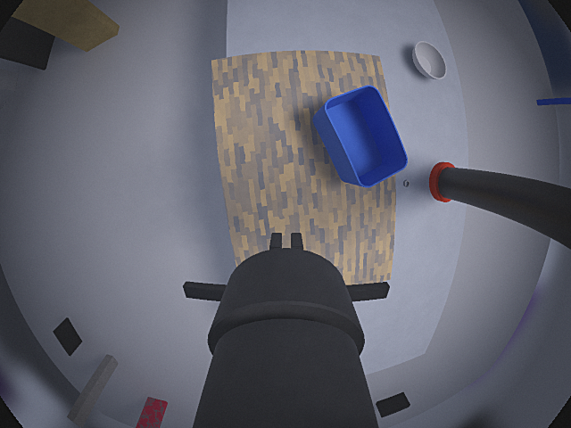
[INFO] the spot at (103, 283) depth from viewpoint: 104.5 cm
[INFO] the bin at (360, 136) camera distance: 34.7 cm
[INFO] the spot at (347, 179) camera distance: 32.8 cm
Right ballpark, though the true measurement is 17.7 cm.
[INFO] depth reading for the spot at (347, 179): 17.7 cm
